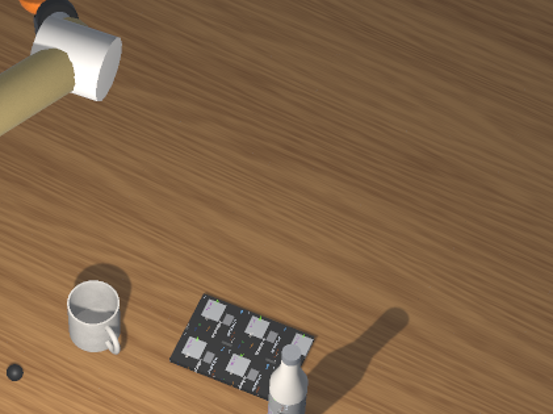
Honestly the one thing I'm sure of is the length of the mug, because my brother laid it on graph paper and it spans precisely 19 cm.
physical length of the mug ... 19 cm.
